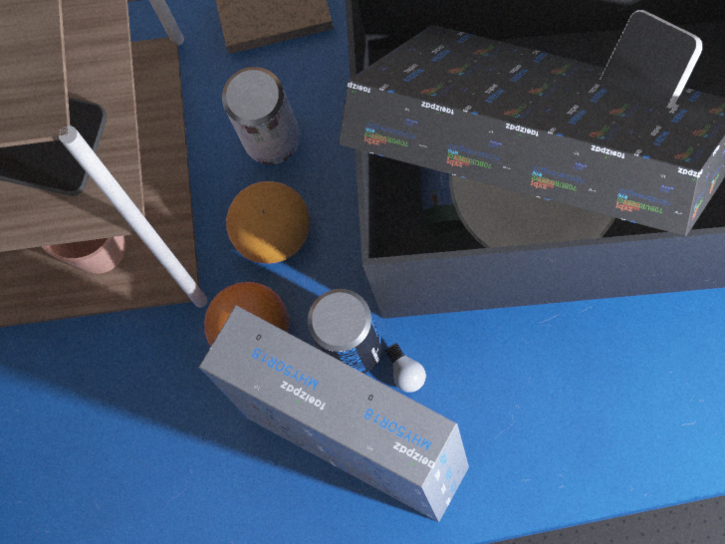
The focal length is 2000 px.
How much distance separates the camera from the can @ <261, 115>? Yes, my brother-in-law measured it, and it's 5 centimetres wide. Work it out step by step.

Actual size ≈ 5.0 cm (given)
Endpoints: (235, 129), (288, 102)
Apparent size = √((288 − 235)² + (129 − 102)²) = 59 px
Depth = focal length × actual size / apparent size = 2000 × 5.0 / 59 = 169.5 cm
